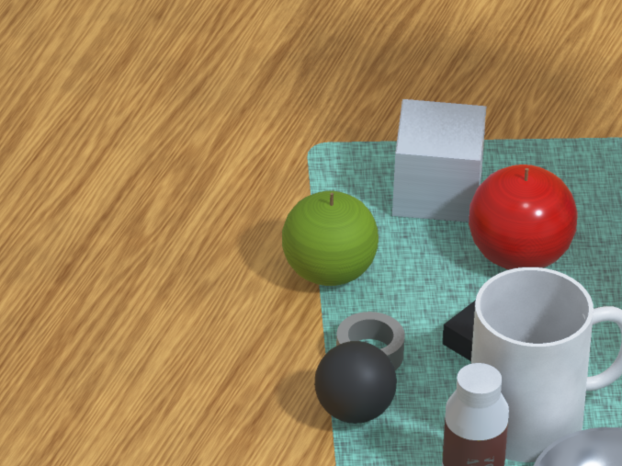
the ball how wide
0.06 m
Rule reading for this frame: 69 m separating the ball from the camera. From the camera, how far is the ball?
Roughly 3.12 m. The 69 m figure must have the wrong number or unit.
